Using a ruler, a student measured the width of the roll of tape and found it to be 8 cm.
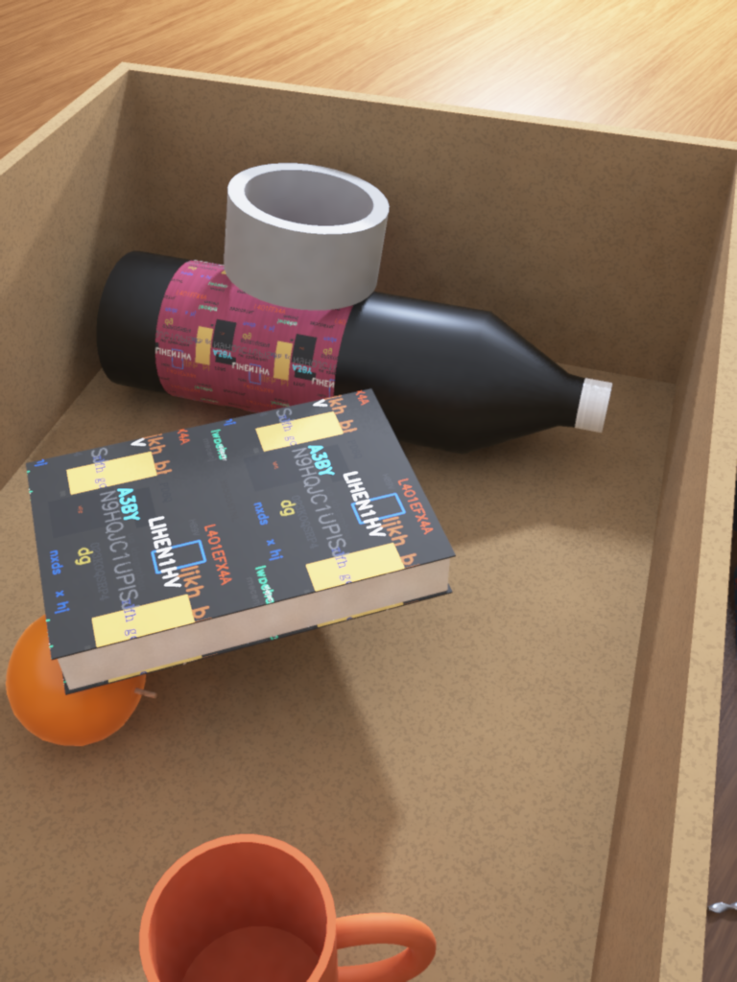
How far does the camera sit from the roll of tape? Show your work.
True size = 8.0 cm (your figure)
Edge pixels: (226, 224), (381, 249)
Size in the image = sqrt((381 - 226)**2 + (249 - 224)**2) = 157 px
Focal length ~ 1020 px
Depth = focal length * true size / size in the image = 1020 * 8.0 / 157 = 52.0 cm
